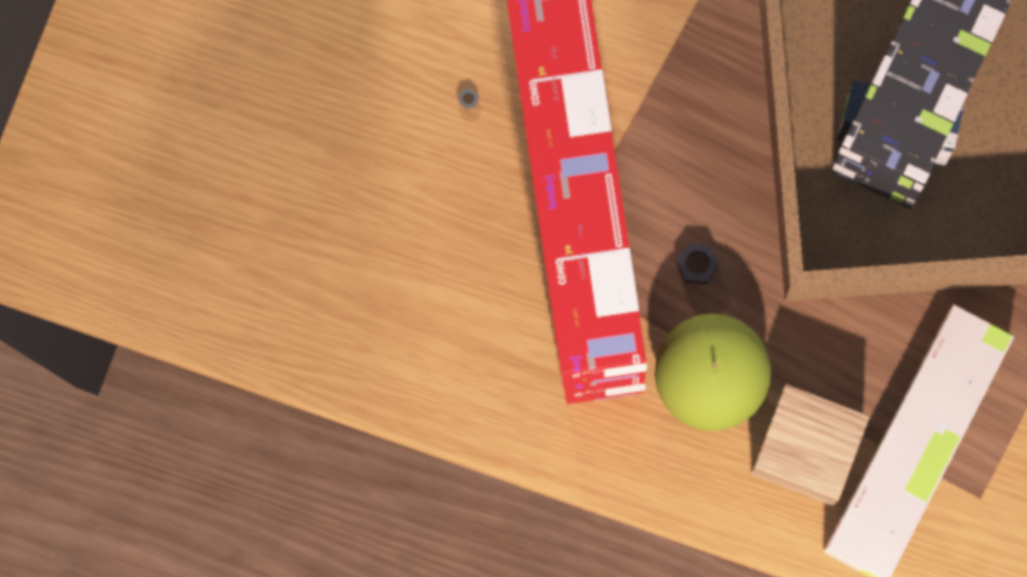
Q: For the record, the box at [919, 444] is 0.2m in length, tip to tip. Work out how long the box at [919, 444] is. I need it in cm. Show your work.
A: Physical span = 20.0 cm (as stated)
So the length is 20.0 cm.
